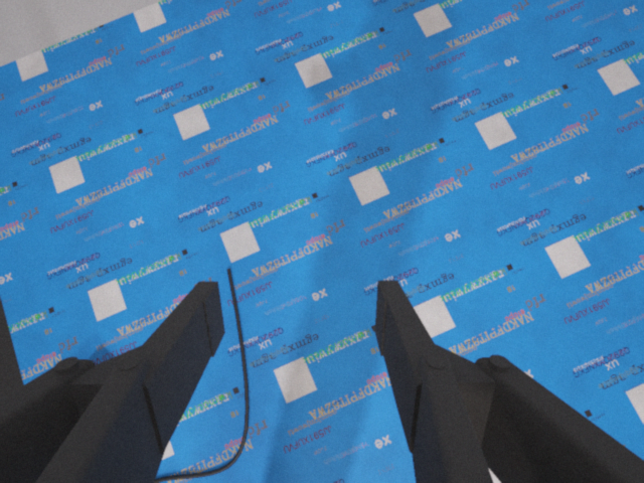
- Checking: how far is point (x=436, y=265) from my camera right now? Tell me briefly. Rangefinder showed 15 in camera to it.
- The depth is 15 in.
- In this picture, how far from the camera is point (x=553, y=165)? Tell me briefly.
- The depth is 15.5 in.
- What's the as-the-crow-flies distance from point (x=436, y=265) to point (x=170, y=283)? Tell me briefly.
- 12.8 in
